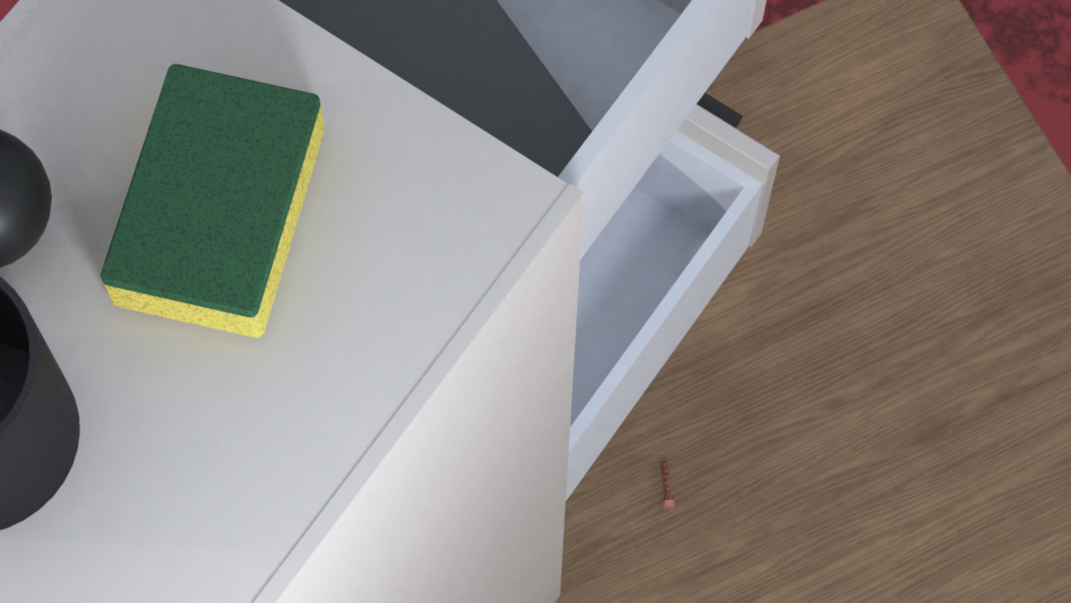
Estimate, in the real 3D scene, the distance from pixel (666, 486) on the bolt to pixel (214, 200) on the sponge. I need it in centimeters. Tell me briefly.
About 71.6 cm, straight-line.
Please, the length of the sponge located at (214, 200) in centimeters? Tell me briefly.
Around 10 cm long.
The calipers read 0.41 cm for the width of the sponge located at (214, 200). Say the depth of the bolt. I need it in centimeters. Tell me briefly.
Roughly 157.8 cm from the viewpoint.
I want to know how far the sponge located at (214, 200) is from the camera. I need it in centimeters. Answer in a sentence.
The sponge located at (214, 200) sits about 91.4 cm away.
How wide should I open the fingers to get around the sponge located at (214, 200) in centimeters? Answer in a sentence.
Roughly 6.6 cm. The 0.41 cm figure must have the wrong number or unit.
